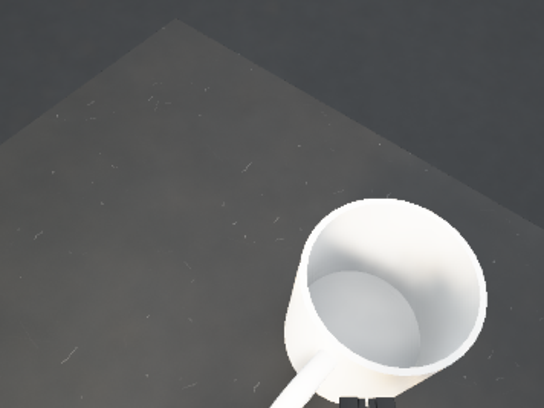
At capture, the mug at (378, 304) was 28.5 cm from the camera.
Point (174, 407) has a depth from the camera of 25 cm.
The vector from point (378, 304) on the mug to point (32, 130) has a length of 27.5 cm.
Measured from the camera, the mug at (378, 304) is 28.5 cm away.
